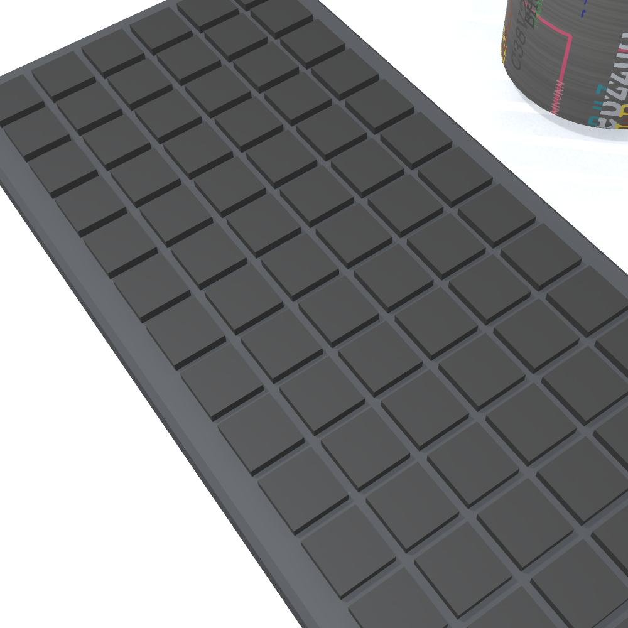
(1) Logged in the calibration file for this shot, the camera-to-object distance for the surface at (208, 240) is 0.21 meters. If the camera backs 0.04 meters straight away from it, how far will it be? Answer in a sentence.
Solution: That comes to 0.25 meters.
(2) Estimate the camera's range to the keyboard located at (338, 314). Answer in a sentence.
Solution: The camera sees the keyboard located at (338, 314) at a depth of 0.198 meters.
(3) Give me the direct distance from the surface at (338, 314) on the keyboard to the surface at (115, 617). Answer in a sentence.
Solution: The surface at (338, 314) on the keyboard and the surface at (115, 617) are 0.074 meters apart.
